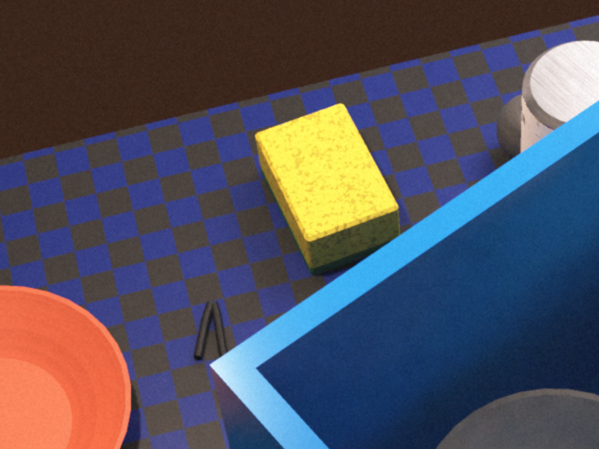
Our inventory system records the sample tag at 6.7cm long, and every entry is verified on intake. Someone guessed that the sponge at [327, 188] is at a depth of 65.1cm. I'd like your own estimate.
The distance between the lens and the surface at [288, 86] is 141.5cm.
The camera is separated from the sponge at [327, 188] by 101.2cm.
